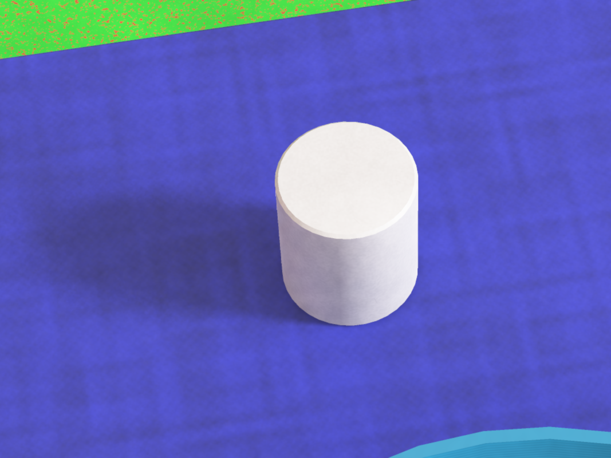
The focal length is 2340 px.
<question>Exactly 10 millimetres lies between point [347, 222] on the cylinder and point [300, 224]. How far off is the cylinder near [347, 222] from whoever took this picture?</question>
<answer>496 millimetres</answer>
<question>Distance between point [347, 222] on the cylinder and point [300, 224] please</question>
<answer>10 millimetres</answer>
